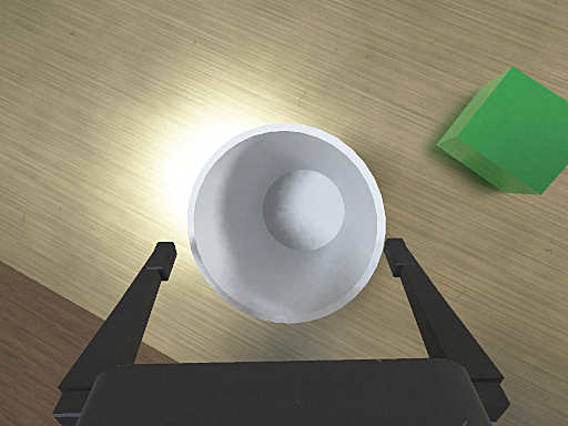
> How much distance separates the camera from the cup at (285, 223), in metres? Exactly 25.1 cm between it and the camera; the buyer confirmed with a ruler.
0.251
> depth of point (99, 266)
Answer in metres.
0.287
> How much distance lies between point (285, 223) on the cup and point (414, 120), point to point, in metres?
0.117
